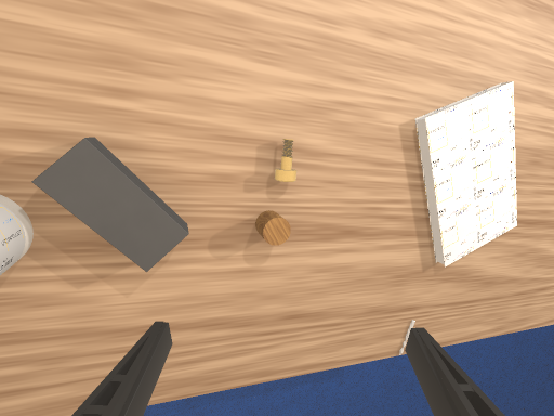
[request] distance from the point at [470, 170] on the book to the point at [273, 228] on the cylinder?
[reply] They're about 28.5 centimetres apart.
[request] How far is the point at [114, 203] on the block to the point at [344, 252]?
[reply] 26.3 centimetres or so.
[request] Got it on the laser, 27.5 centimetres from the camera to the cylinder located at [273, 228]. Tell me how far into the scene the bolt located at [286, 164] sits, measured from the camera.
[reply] 27.7 centimetres from the camera.
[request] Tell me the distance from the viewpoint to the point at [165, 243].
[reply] The depth is 24.1 centimetres.
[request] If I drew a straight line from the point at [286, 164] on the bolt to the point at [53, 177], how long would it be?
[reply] 18.2 centimetres
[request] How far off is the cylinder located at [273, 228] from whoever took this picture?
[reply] No need to estimate: it's 27.5 centimetres.
